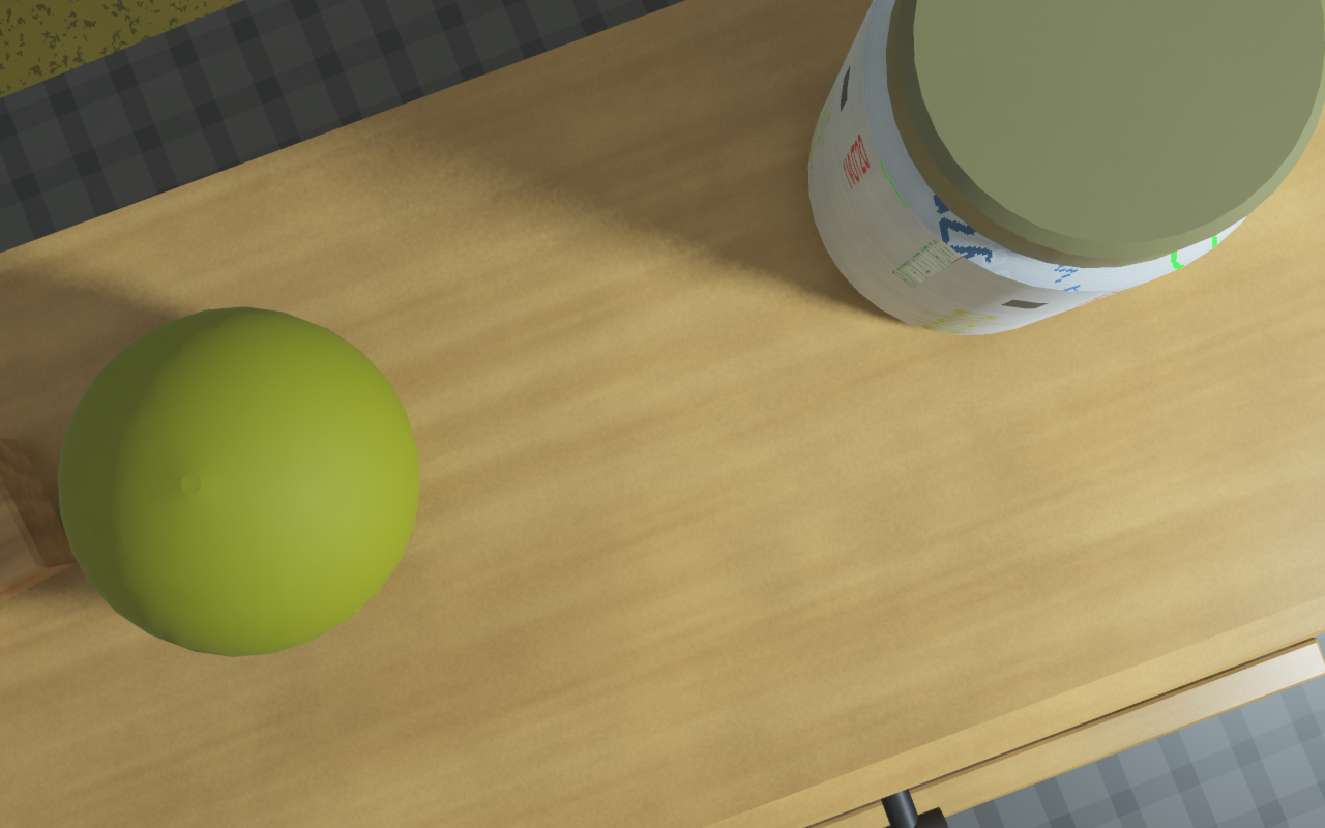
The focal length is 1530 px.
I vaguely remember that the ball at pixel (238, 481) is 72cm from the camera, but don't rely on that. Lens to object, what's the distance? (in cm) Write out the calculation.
True span ~ 6.4 cm
Opposite edges: (71, 418), (405, 545)
Span in the image = sqrt((405 - 71)**2 + (545 - 418)**2) = 357 px
Depth = focal length * true span / span in the image = 1530 * 6.4 / 357 = 27.4 cm
